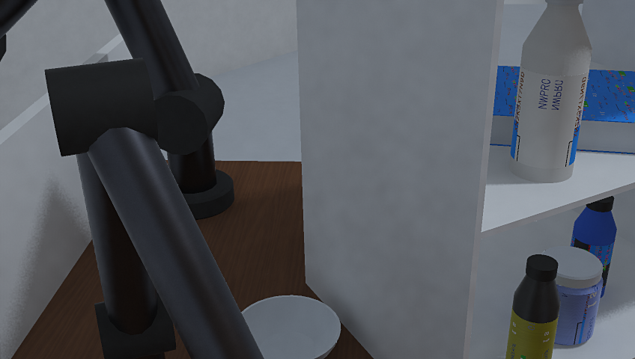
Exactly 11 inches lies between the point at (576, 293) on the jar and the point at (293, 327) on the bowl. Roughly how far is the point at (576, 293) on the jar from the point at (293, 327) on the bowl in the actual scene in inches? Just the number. 11
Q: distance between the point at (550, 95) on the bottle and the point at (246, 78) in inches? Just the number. 109.1
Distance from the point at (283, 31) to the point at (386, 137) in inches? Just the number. 119.3
